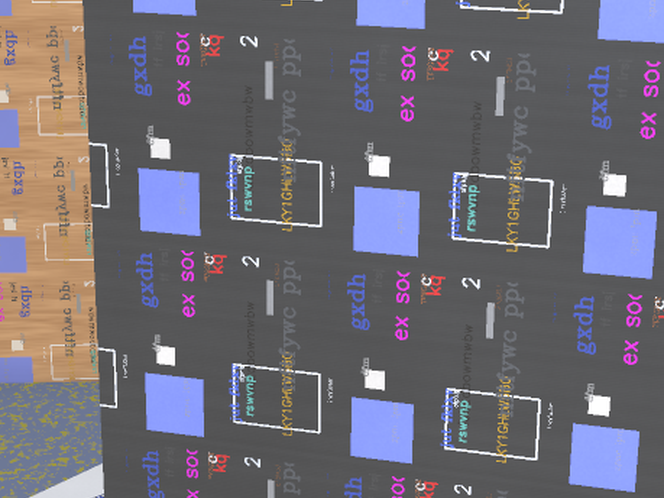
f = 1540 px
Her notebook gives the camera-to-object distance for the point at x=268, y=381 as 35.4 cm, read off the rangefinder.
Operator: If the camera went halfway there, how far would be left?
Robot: 17.7 cm.
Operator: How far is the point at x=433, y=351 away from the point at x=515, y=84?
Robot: Roughly 6.3 cm.
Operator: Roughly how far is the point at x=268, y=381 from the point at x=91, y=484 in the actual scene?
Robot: Roughly 11.4 cm.
